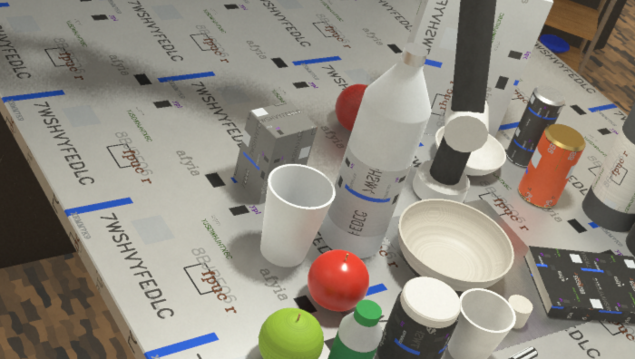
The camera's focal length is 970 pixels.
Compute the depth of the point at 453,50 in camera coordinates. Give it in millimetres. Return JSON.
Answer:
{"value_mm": 1506}
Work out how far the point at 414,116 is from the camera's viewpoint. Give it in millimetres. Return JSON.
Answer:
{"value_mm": 1187}
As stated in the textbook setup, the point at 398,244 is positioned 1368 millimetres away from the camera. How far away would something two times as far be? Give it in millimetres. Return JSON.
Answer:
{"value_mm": 2736}
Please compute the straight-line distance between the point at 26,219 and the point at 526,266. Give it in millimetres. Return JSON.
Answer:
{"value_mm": 1142}
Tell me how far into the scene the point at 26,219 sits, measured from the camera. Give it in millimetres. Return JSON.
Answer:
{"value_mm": 2073}
